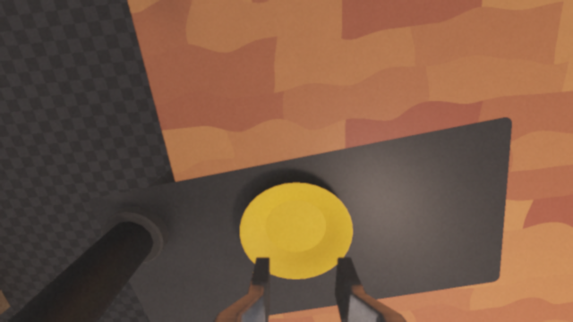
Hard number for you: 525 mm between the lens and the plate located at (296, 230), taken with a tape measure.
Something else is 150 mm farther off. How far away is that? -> 675 mm
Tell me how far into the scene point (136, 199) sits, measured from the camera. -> 511 mm
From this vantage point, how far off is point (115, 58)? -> 1421 mm
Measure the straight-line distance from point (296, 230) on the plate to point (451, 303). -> 424 mm
